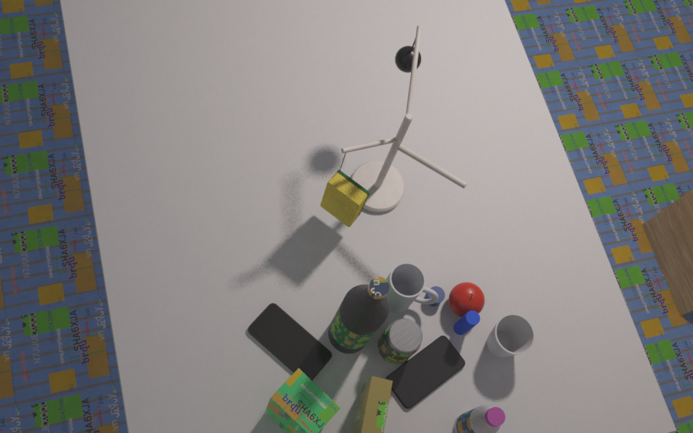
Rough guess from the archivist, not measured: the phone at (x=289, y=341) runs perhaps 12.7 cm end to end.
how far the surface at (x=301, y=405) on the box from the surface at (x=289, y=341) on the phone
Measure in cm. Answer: 20.9
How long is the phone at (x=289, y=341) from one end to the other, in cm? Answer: 14.9
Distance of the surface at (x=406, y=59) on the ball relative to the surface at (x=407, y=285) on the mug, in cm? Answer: 42.1
